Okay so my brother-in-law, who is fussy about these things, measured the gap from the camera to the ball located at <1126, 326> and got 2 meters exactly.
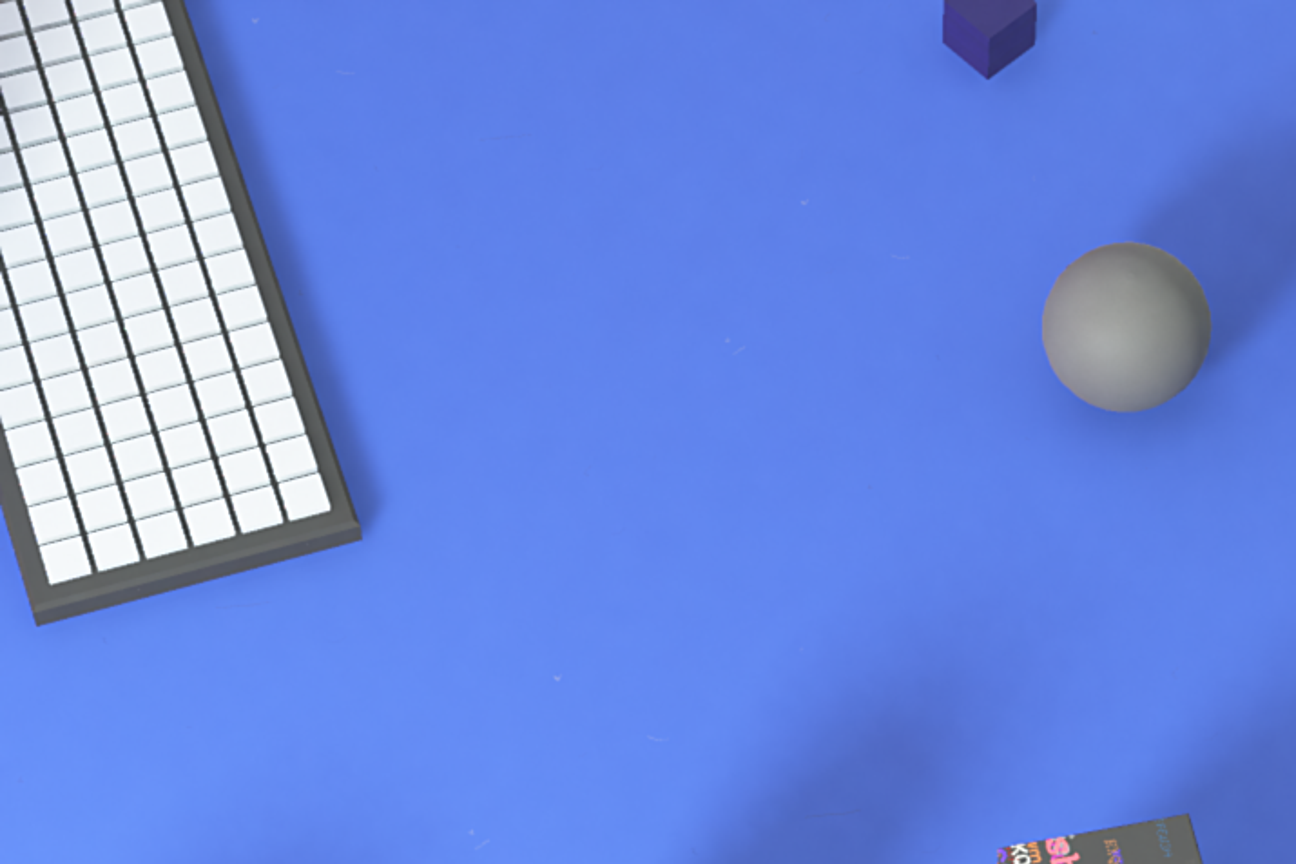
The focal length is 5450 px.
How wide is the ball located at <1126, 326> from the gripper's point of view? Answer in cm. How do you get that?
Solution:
Depth = 200.0 cm (from the question)
Edge pixels: (1043, 327), (1209, 327)
Size in the image = 1209 − 1043 = 166 px
Physical size = depth × size in the image / focal length = 200.0 × 166 / 5450 = 6.1 cm
